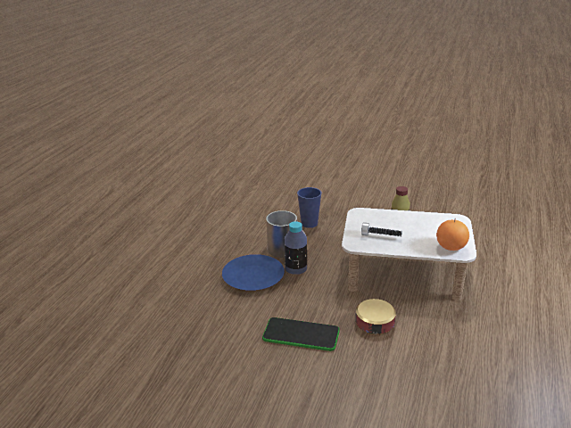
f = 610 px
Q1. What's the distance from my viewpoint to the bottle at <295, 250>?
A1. approx. 144.8 cm

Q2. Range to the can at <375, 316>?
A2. approx. 128.1 cm

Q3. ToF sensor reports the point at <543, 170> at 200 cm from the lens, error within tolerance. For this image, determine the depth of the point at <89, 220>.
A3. approx. 177.2 cm

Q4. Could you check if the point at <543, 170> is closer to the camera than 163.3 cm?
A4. no

